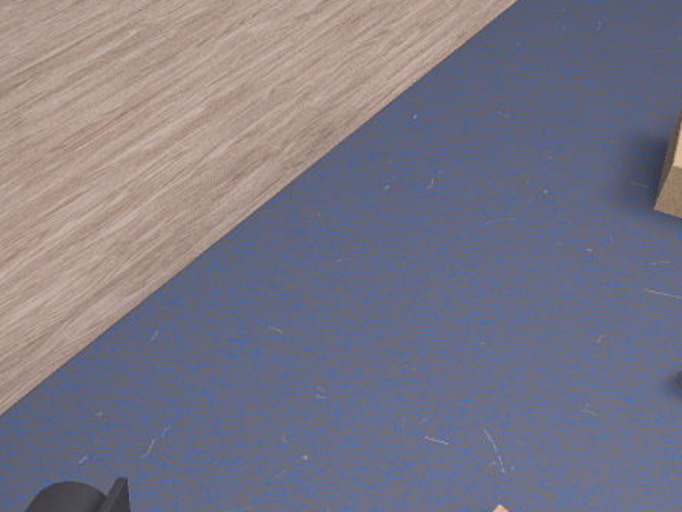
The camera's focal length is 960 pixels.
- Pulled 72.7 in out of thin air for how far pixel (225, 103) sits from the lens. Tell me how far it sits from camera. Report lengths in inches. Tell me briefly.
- The depth of pixel (225, 103) is 61.6 in.
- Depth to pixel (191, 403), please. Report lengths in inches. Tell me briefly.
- The z-distance from the camera to pixel (191, 403) is 16.8 in.
